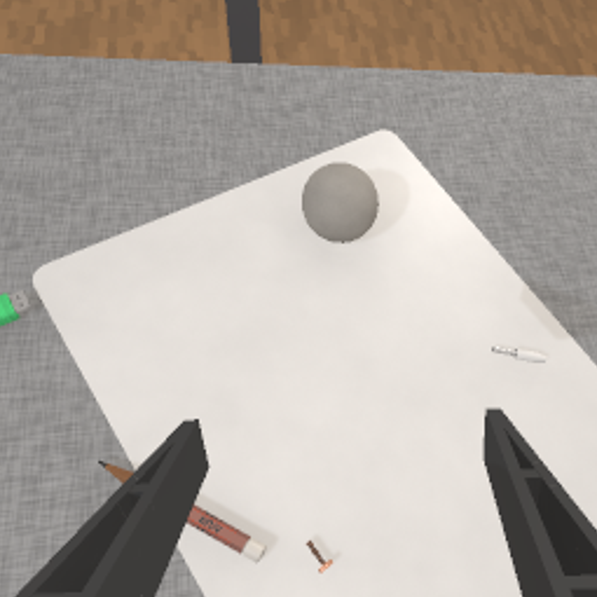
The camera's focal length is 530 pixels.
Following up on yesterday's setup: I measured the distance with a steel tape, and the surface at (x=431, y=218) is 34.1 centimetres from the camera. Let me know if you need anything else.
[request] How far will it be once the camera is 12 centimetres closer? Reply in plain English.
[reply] It works out to 22.1 centimetres.
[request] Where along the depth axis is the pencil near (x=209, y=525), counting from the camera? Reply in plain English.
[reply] The camera is 23.8 centimetres from the pencil near (x=209, y=525).
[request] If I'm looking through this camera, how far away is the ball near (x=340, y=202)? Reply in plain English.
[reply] That's 29.4 centimetres.
